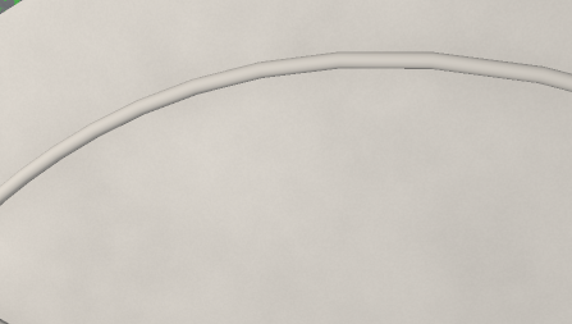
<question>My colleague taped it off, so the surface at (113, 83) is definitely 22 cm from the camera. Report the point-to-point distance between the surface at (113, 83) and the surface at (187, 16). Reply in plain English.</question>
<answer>I get 3.4 cm.</answer>
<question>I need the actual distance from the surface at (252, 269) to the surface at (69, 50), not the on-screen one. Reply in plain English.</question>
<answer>Straight line: 9.5 cm.</answer>
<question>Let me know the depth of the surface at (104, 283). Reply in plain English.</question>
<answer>The depth is 23.2 cm.</answer>
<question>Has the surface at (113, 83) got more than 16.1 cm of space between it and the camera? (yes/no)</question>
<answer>yes</answer>
